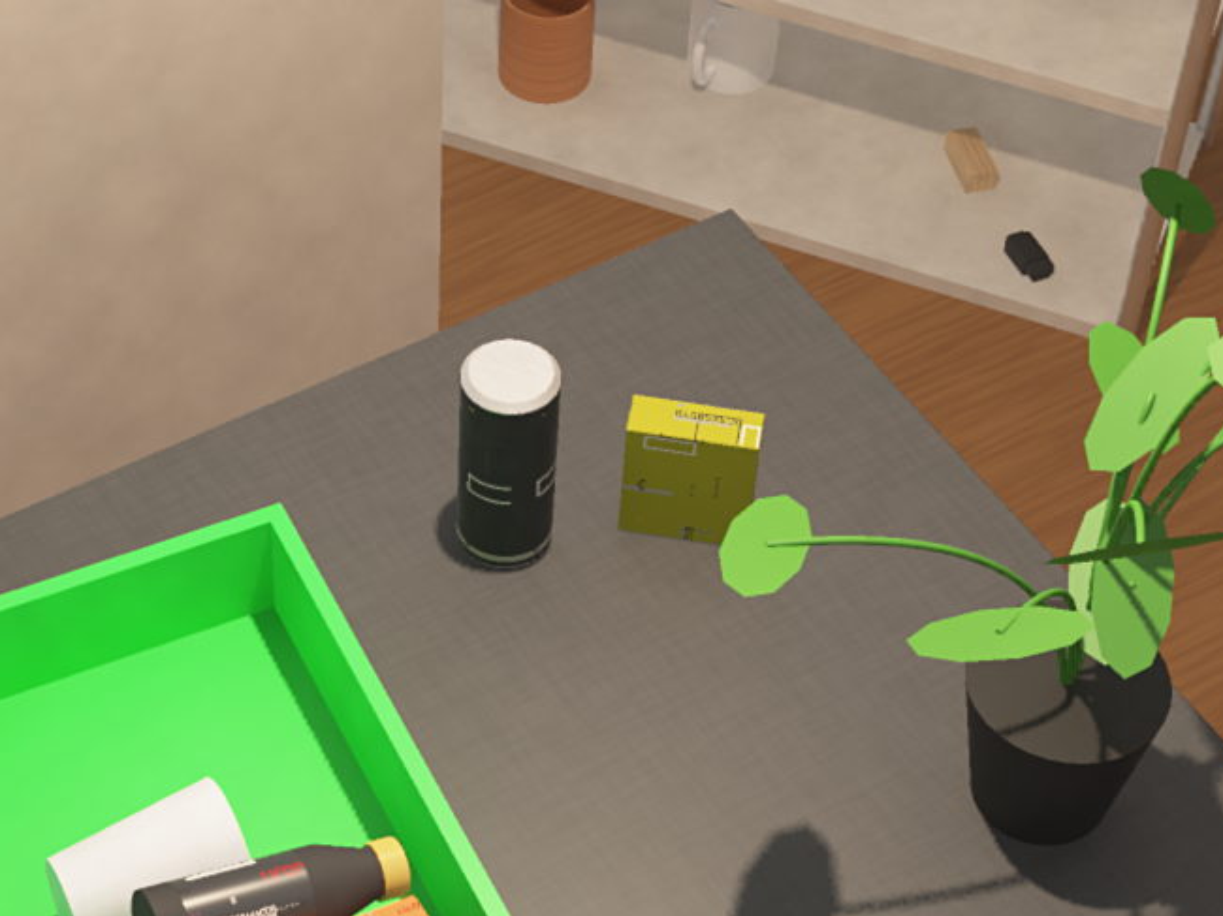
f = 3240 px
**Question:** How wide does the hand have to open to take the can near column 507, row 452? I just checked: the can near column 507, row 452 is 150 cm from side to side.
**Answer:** That 150 cm doesn't fit this picture. I'd estimate 5 cm.

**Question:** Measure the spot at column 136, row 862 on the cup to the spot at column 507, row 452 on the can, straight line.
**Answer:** 31 cm.

